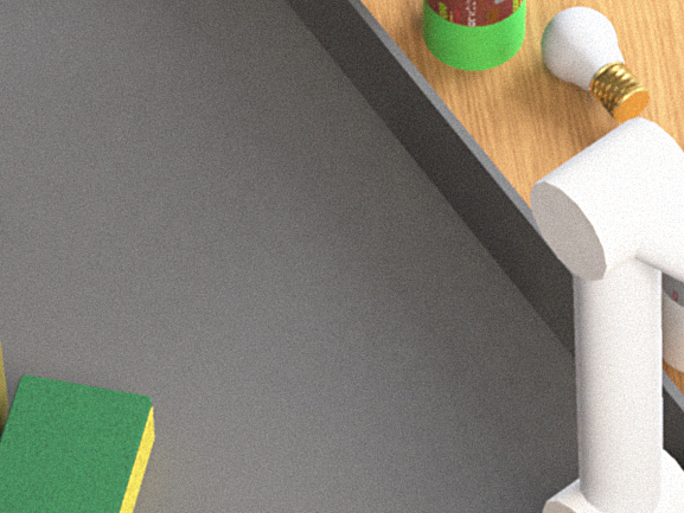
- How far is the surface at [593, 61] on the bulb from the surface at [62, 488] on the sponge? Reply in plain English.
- My estimate is 1.4 ft.
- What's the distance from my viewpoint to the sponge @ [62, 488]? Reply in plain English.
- About 8.2 ft.
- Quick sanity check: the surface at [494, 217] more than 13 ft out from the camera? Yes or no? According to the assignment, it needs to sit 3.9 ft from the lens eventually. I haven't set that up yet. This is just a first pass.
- no
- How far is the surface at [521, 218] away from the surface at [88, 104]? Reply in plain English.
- The distance is about 0.9 ft.
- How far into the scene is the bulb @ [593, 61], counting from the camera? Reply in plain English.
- 8.8 ft.
